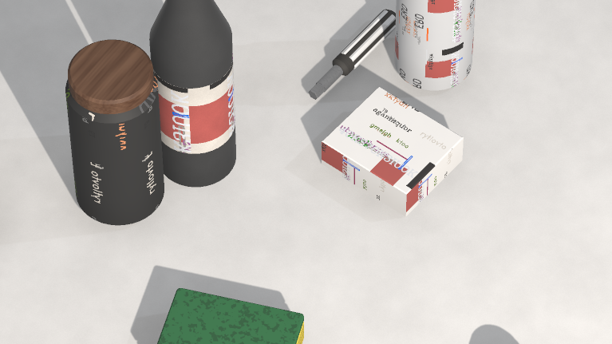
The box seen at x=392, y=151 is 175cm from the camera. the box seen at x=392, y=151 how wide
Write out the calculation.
Distance = 175.0 cm (your figure)
Endpoints: (344, 120), (441, 181)
Size in pixels = √((441 - 344)² + (181 - 120)²) = 115 px
Focal length ≈ 3070 px
Real size = distance × size in pixels / focal length = 175.0 × 115 / 3070 = 6.6 cm
